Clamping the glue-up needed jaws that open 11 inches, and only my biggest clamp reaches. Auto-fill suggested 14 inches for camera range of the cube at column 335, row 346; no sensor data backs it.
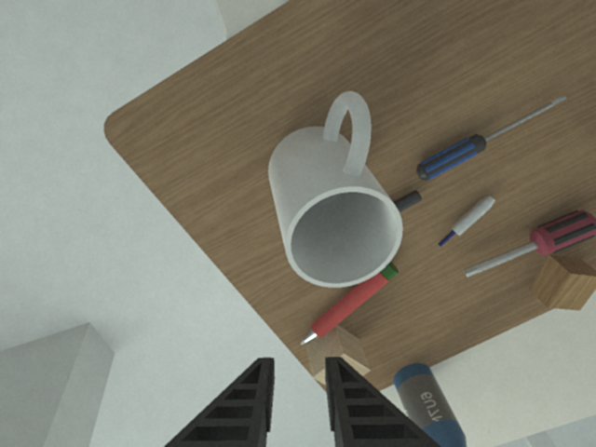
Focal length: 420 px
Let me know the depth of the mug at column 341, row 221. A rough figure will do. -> 12 inches.
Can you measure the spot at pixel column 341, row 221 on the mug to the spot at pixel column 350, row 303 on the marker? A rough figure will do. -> 4 inches.
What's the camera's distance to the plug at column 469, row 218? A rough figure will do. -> 14 inches.
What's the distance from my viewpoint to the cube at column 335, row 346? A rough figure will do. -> 15 inches.
